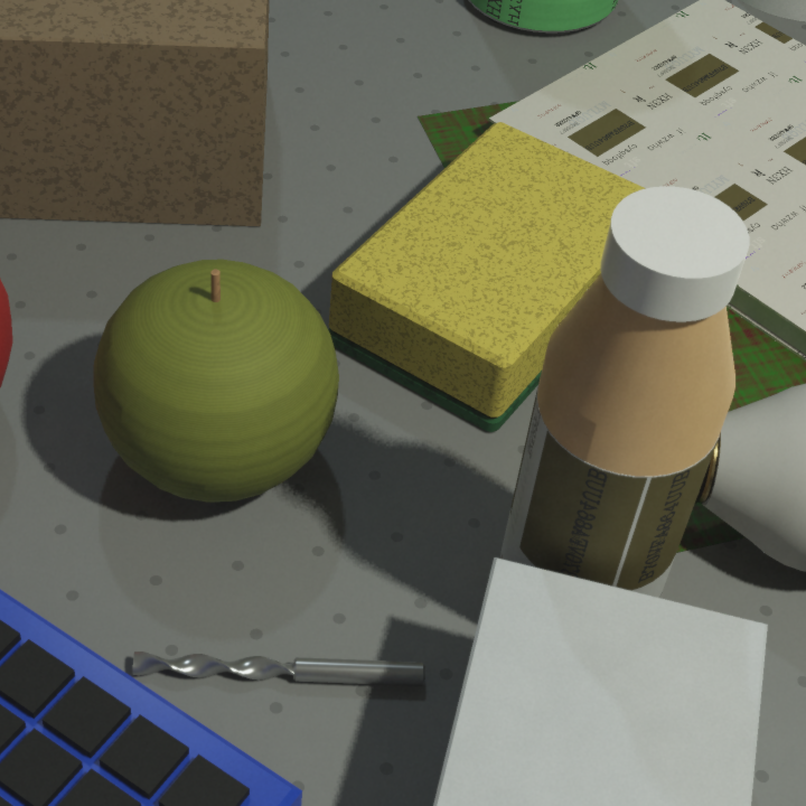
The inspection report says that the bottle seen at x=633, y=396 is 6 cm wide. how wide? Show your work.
Actual size ≈ 6.0 cm (from the question)
So the width is 6.0 cm.
